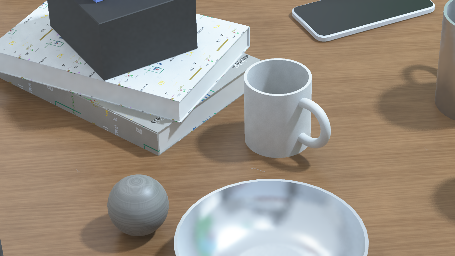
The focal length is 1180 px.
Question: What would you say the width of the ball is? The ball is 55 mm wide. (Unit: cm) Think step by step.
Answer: Actual size = 5.5 cm (from the question)
No estimate is needed, so the answer is 5.5 cm.
